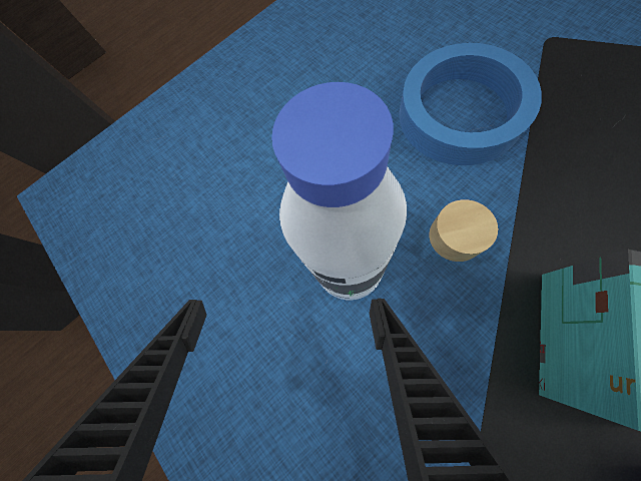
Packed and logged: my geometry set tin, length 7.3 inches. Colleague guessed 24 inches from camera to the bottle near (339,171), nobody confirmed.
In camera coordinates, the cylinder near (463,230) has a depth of 7.7 inches.
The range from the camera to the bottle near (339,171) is 2.6 inches.
